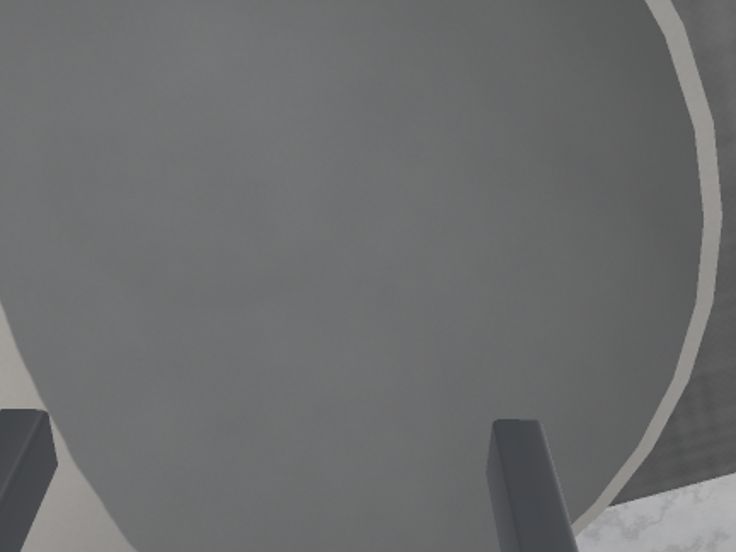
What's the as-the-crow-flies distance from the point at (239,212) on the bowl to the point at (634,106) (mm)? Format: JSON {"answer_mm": 100}
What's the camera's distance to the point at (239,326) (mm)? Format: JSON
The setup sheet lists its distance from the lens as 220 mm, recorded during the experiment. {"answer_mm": 220}
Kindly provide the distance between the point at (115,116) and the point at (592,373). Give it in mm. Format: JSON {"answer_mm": 120}
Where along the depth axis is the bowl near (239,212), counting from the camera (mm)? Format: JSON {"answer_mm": 205}
